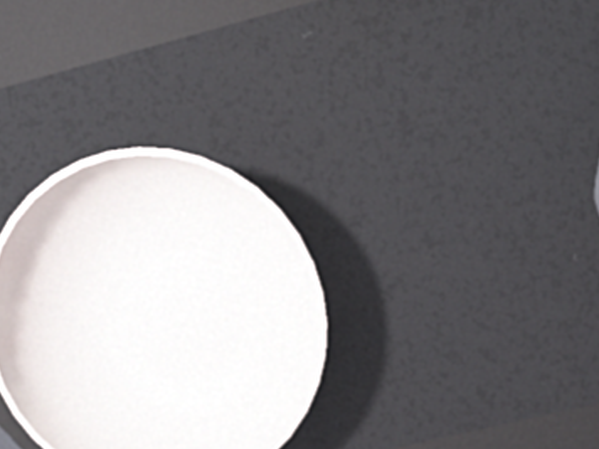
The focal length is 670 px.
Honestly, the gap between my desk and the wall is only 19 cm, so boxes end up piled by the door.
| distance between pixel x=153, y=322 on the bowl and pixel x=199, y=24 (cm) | 17 |
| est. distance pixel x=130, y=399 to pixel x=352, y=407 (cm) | 13 |
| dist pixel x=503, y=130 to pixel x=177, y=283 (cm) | 20 |
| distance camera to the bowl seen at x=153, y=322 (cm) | 40 |
